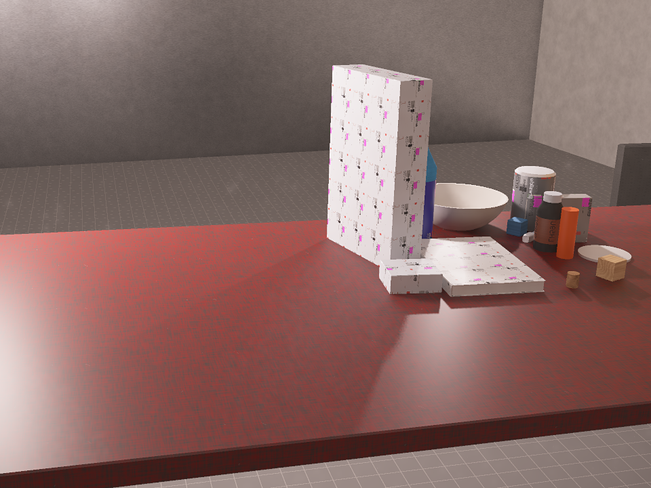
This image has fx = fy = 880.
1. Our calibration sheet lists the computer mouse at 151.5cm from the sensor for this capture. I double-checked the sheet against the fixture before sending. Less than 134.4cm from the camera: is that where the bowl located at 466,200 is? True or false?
false
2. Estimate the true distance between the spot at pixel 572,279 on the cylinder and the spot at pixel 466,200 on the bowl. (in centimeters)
40.3
